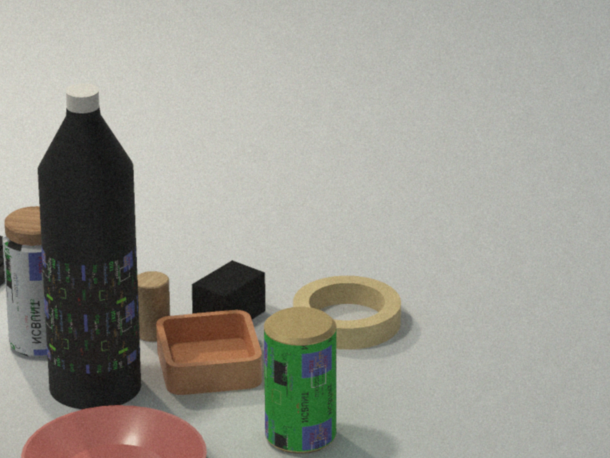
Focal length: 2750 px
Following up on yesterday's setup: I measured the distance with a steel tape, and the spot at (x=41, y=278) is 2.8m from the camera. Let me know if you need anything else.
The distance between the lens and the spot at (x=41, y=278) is 2.8m.
